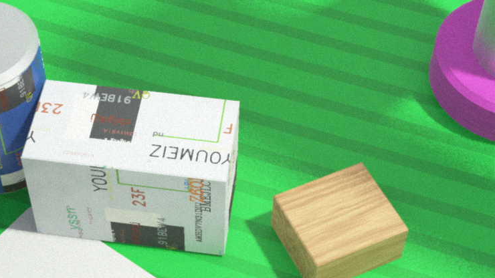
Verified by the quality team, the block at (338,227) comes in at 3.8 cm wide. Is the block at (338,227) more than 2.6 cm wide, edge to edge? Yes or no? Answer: yes
